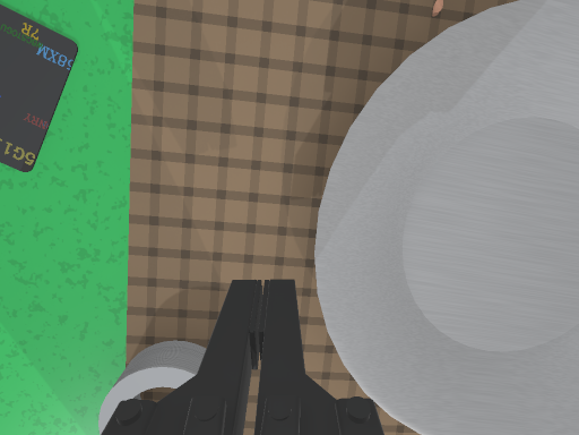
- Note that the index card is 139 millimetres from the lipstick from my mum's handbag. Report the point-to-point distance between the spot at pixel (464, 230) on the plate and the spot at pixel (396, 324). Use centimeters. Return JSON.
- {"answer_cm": 5}
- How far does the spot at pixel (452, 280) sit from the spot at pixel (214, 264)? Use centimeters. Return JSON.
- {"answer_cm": 10.5}
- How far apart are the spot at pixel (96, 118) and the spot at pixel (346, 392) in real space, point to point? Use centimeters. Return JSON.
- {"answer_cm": 16}
